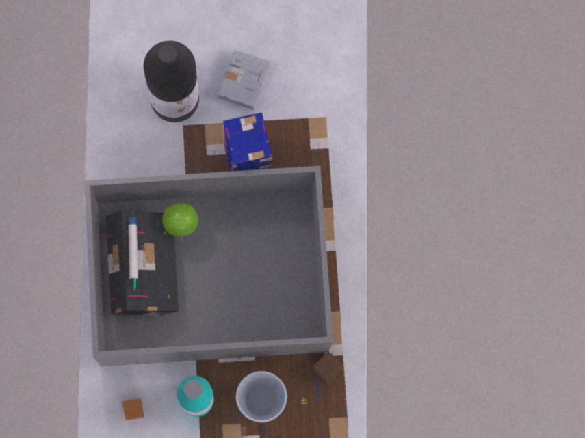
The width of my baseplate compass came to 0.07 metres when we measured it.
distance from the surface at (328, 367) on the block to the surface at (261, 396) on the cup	0.13 metres
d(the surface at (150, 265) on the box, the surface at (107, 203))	0.17 metres
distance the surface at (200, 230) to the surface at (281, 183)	0.18 metres
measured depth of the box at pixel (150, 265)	3.1 metres
